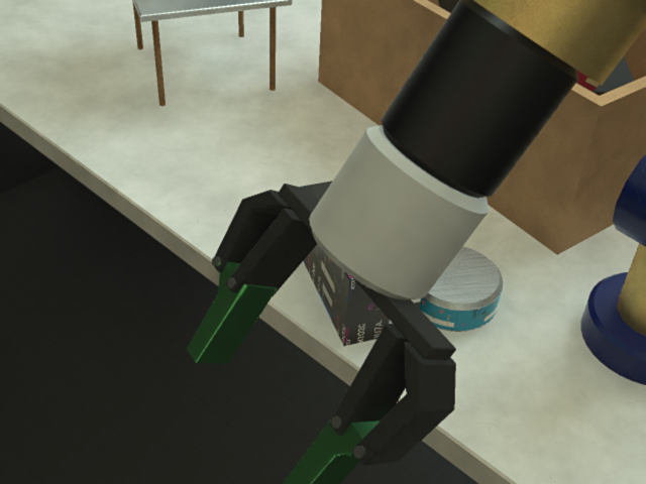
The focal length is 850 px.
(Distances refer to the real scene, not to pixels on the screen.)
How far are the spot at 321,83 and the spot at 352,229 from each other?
About 78.6 cm.
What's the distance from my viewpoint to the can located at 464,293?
About 73.8 cm.
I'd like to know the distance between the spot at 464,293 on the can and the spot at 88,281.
About 141.1 cm.
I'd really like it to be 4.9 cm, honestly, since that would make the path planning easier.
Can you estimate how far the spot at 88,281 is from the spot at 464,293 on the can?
About 141.1 cm.
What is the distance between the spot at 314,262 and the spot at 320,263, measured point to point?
About 2 cm.
